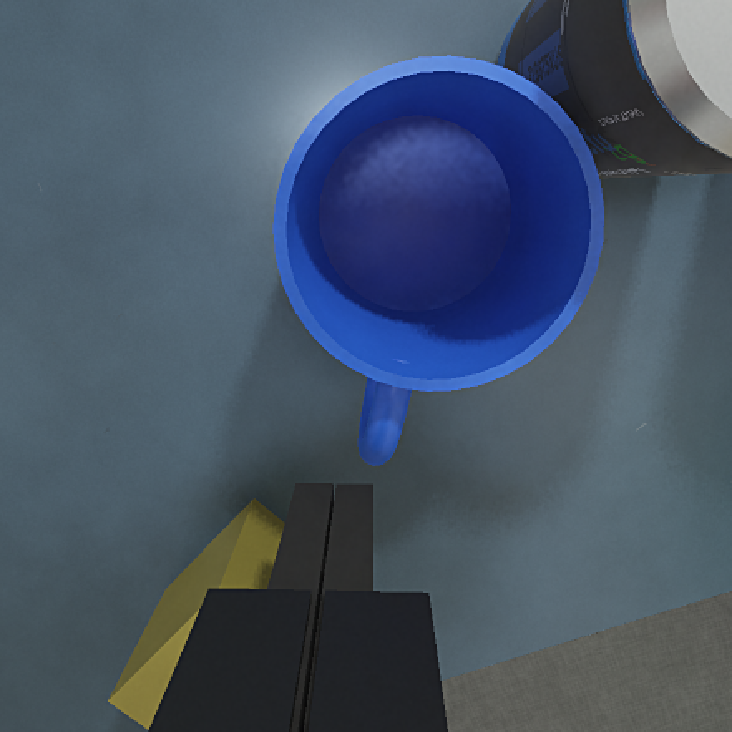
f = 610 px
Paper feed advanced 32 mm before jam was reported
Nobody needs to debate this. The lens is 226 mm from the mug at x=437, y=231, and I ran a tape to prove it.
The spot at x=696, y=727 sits 1347 mm from the camera.
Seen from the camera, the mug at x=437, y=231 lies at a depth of 226 mm.
